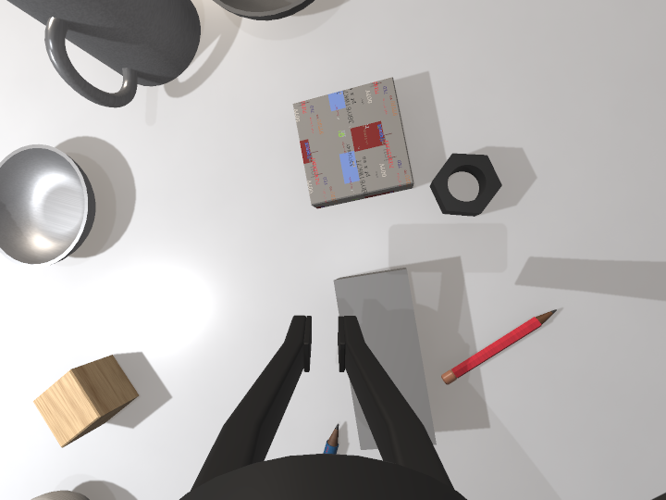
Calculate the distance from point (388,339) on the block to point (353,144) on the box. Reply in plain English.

Between point (388,339) on the block and point (353,144) on the box, the distance is 13.4 centimetres.

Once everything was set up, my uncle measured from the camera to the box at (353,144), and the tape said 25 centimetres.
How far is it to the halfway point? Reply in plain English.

That comes to 12.5 centimetres.

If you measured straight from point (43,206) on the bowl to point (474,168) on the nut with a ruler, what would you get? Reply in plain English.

Straight-line distance, point (43,206) on the bowl to point (474,168) on the nut: 35.7 centimetres.

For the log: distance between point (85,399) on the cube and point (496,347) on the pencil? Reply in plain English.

In the real scene, point (85,399) on the cube and point (496,347) on the pencil are separated by 29.5 centimetres, point to point.

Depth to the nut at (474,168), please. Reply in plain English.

In camera coordinates, the nut at (474,168) has a depth of 24.2 centimetres.

